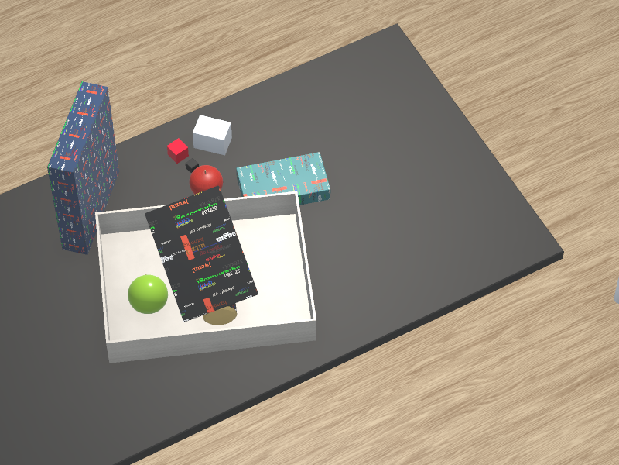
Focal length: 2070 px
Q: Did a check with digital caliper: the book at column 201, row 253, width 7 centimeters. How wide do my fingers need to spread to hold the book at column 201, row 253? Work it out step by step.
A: Real span ≈ 7.0 cm (your figure)
There's nothing to calculate: the width is 7.0 cm.
